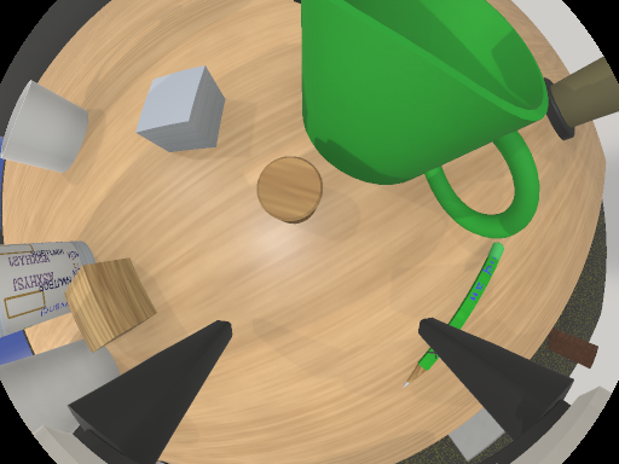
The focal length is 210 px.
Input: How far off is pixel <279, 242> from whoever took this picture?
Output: 10.9 cm from the camera.
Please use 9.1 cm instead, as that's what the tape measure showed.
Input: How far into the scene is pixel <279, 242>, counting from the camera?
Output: It's 9.1 cm away.
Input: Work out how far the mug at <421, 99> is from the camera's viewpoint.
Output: Depth: 3 cm.
